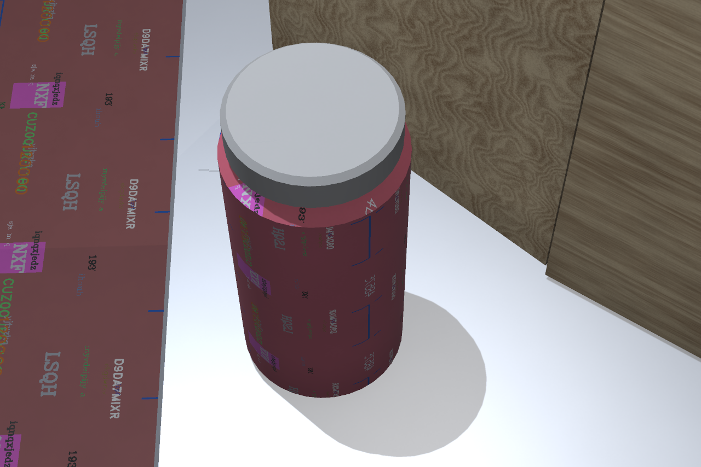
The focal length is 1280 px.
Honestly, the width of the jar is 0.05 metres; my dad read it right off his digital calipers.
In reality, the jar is 0.05 metres wide.
